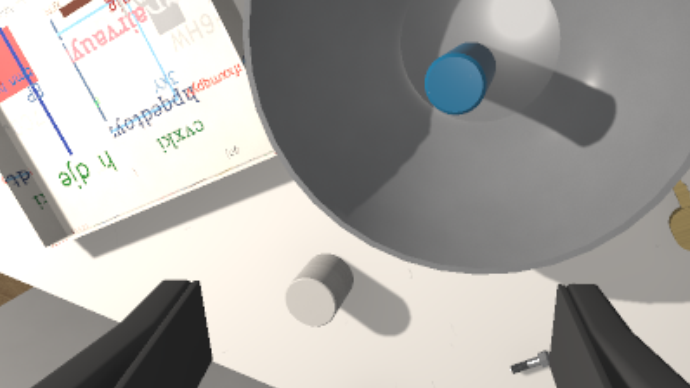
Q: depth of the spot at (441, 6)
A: Around 9.4 inches.
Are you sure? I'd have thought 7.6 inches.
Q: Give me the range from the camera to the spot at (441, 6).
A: Around 9.4 inches.
